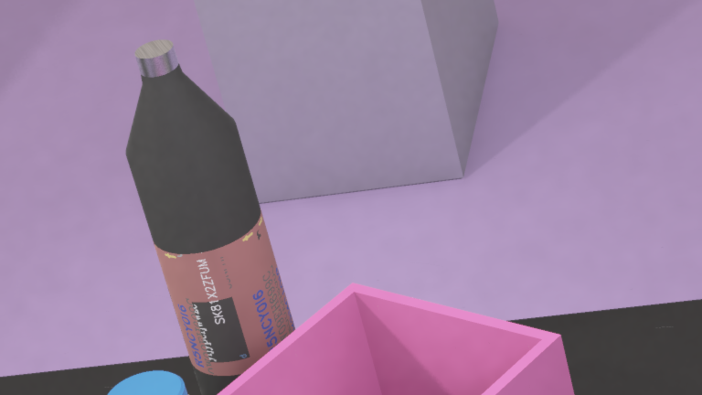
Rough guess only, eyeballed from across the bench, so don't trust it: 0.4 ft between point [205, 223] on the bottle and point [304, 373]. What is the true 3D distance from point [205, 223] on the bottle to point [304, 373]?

0.5 ft

